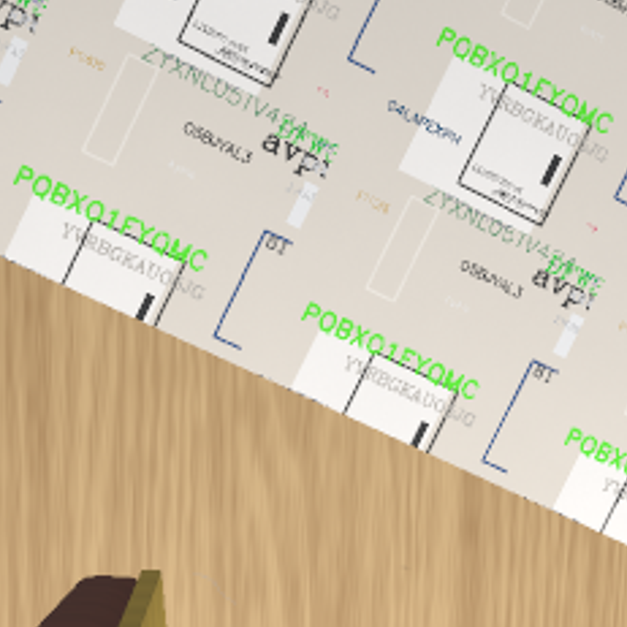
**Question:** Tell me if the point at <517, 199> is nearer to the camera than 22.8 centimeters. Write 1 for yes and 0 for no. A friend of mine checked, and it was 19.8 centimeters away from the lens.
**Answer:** 1

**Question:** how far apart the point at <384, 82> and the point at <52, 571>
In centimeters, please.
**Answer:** approx. 8.8 centimeters

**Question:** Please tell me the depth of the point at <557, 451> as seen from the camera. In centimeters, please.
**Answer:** approx. 20.3 centimeters

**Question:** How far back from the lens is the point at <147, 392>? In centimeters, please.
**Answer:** approx. 20 centimeters

